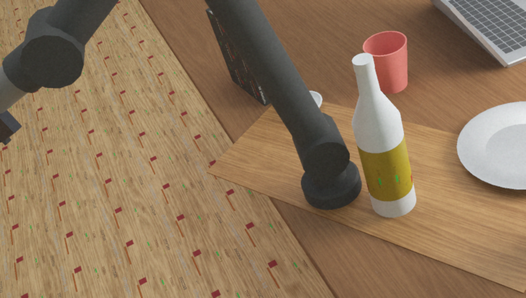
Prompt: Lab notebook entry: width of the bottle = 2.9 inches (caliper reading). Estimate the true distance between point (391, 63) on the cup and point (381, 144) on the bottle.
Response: Straight line: 13.8 inches.

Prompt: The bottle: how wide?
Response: From what you told me, 2.9 inches.

